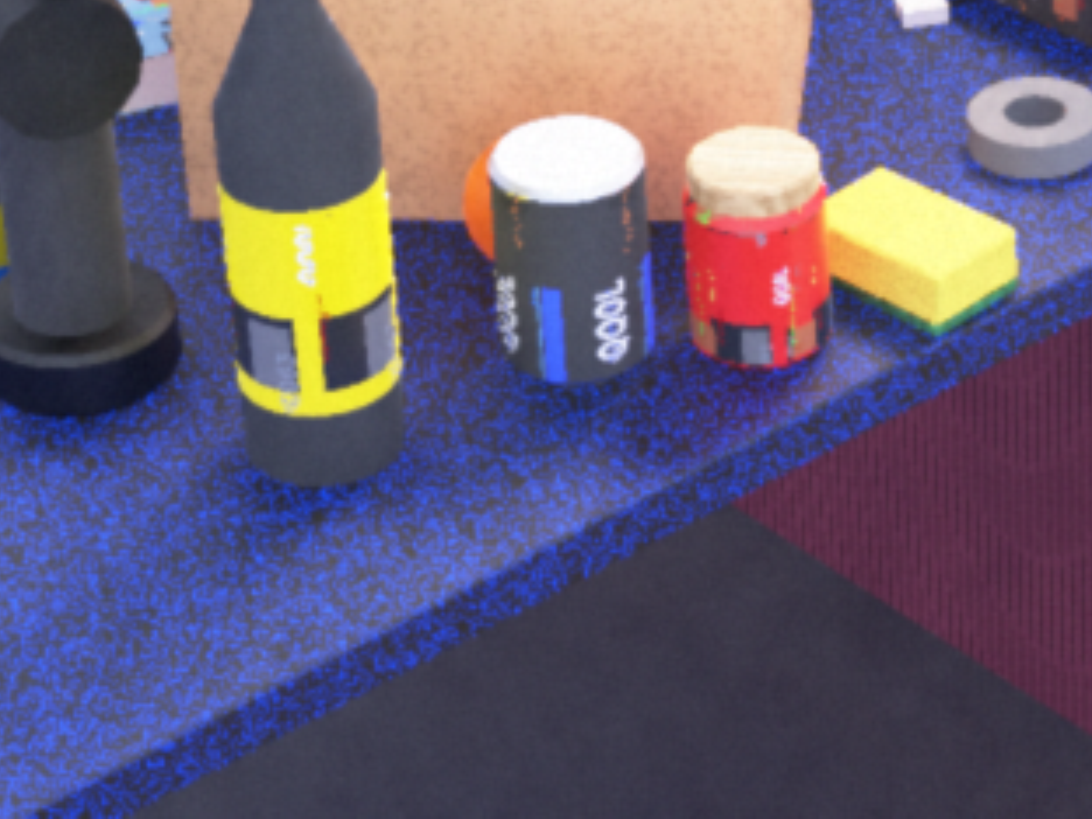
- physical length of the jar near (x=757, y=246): 0.11 meters
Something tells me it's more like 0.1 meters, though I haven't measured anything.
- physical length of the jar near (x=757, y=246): 0.11 meters
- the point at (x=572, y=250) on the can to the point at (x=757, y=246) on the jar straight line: 0.09 meters
